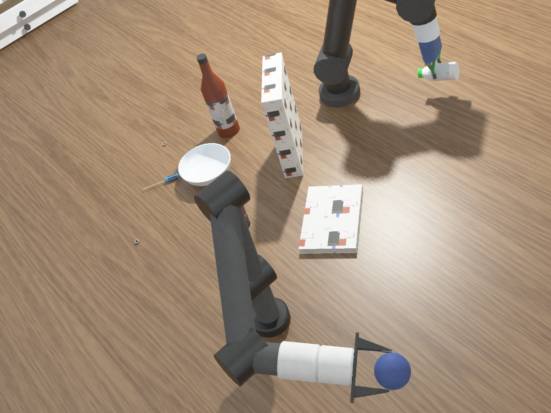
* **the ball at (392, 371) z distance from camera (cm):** 123
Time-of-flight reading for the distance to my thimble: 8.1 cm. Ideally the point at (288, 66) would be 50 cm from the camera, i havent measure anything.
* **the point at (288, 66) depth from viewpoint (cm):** 244
